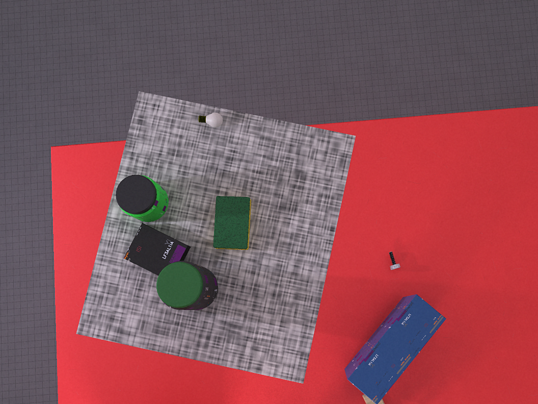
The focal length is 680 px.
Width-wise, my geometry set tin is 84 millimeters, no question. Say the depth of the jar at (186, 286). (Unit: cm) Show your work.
Real size ≈ 7.9 cm
Endpoints: (187, 261), (187, 309)
Apparent size = 309 - 261 = 48 px
Distance from the camera = focal length · real size / apparent size = 680 · 7.9 / 48 = 111.9 cm
